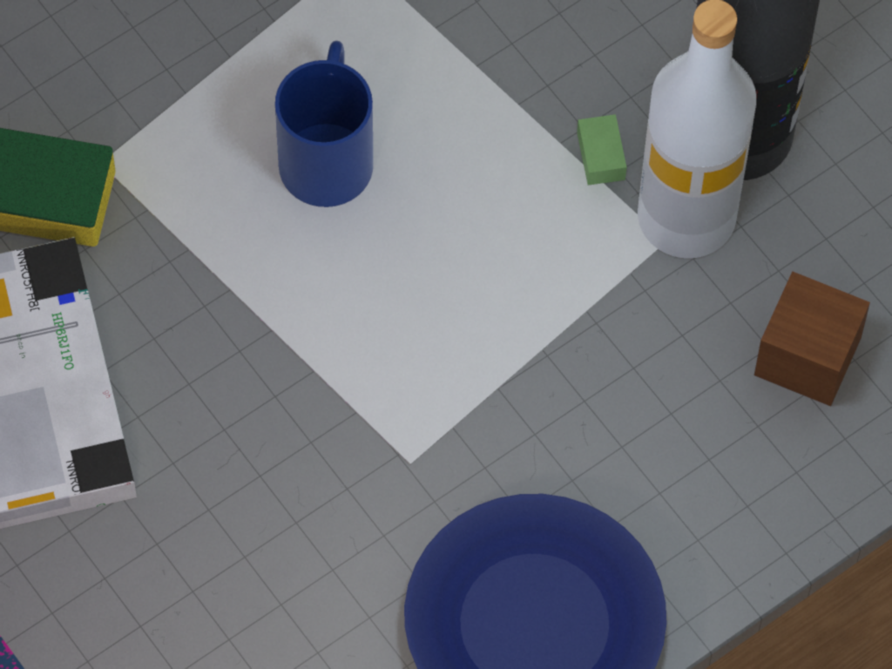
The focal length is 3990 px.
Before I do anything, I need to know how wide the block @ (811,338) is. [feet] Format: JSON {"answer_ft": 0.2}
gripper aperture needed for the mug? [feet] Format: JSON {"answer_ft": 0.2}
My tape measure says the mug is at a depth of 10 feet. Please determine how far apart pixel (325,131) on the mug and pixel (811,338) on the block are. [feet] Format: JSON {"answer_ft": 1.4}
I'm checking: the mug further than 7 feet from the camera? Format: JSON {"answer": true}
